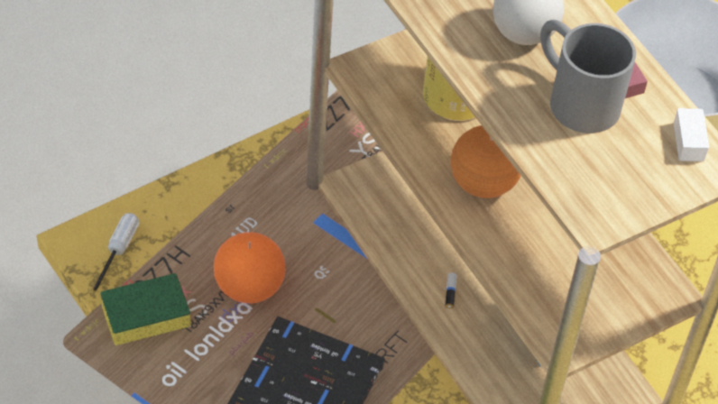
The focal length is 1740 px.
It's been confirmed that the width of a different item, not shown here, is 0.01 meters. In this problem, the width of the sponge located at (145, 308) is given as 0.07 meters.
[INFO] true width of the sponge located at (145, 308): 0.07 meters
